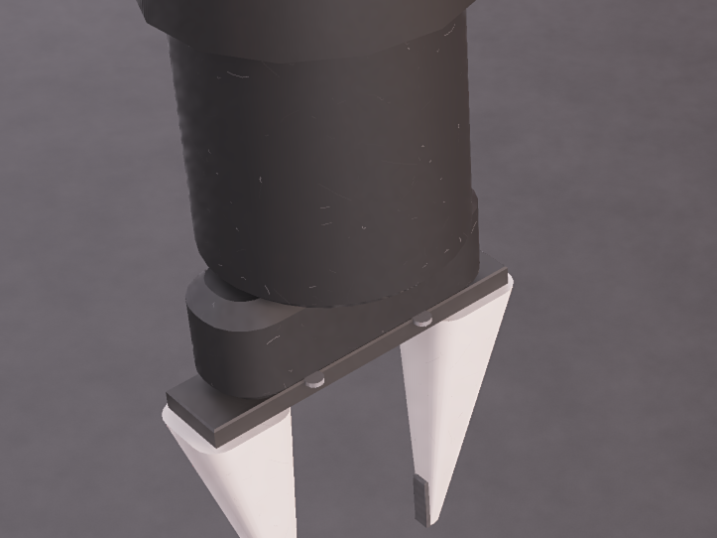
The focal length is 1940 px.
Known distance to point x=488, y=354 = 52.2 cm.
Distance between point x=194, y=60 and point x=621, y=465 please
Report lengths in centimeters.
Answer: about 79.9 cm
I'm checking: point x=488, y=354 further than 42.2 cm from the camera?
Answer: yes
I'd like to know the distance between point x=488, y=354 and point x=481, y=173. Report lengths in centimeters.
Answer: about 97.9 cm
